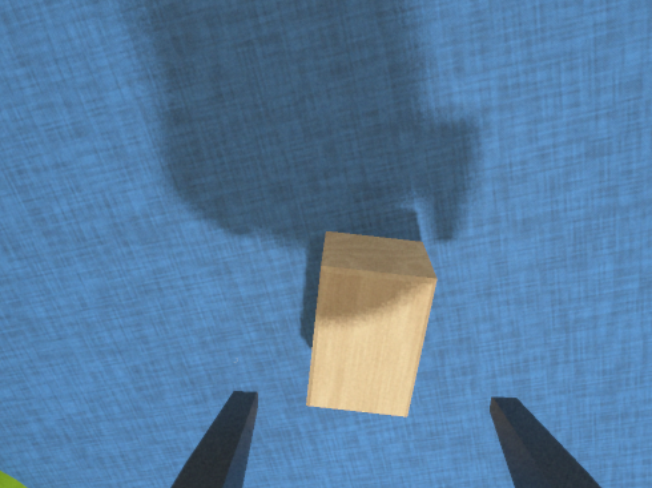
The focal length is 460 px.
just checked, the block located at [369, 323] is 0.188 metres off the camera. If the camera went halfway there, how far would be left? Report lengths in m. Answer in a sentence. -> It works out to 0.094 metres.
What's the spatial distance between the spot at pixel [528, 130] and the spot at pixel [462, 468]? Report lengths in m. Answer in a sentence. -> I get 0.199 metres.
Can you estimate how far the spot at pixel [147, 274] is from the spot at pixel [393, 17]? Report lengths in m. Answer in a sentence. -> I get 0.167 metres.
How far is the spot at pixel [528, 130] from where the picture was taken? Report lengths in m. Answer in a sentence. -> The camera is 0.198 metres from the spot at pixel [528, 130].
